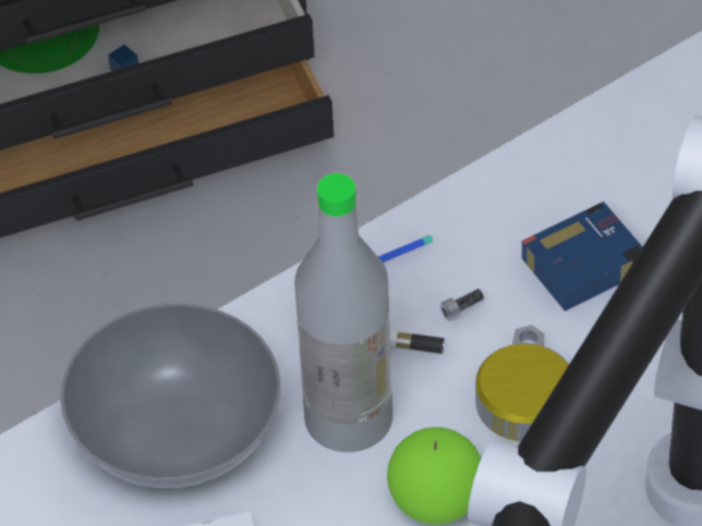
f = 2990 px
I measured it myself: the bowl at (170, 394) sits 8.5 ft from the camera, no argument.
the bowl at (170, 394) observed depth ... 8.5 ft
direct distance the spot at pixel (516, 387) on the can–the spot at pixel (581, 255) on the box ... 0.5 ft
